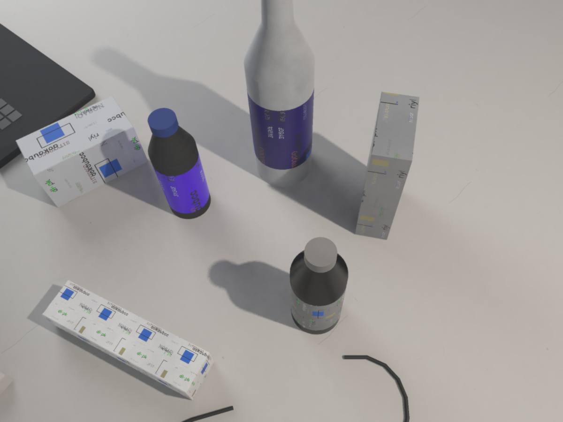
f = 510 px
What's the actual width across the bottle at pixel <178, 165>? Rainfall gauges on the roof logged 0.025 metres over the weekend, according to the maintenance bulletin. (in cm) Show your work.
Depth ≈ 57.7 cm
Edges: (155, 172), (198, 154)
Span in pixels = sqrt((198 - 155)^2 + (172 - 154)^2) = 47 px
Actual span = depth * span in pixels / focal length = 57.7 * 47 / 510 = 5.3 cm
